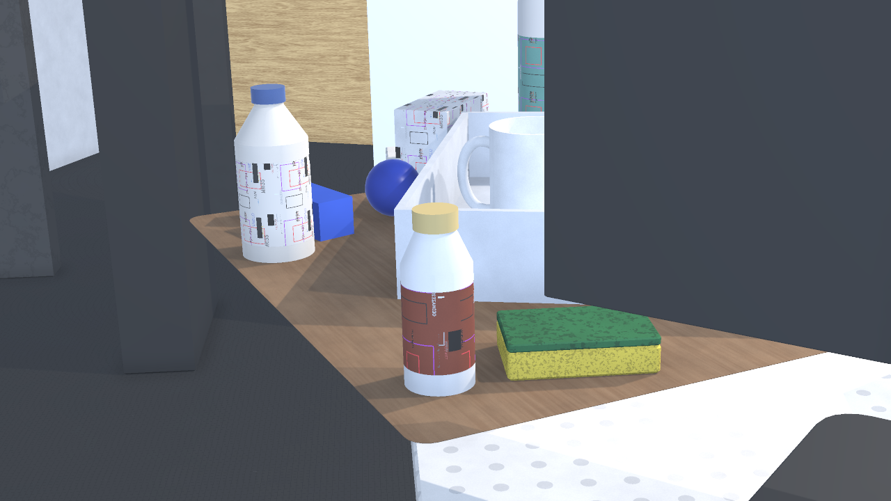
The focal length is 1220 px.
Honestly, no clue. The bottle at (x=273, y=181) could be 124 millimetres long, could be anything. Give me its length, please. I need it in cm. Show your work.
Distance: about 106.9 cm
Opposite edges: (267, 84), (280, 261)
Span in the image = sqrt((280 - 267)^2 + (261 - 84)^2) = 177 px
True span = distance * span in the image / focal length = 106.9 * 177 / 1220 = 15.5 cm
